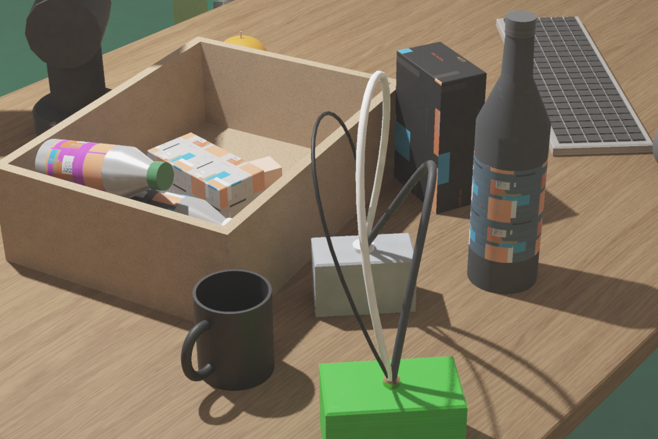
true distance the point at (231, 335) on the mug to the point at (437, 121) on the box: 40 cm
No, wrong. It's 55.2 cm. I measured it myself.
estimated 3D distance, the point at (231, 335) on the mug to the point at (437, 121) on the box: 55.2 cm
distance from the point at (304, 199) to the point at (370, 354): 27.3 cm
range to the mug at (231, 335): 163.9 cm
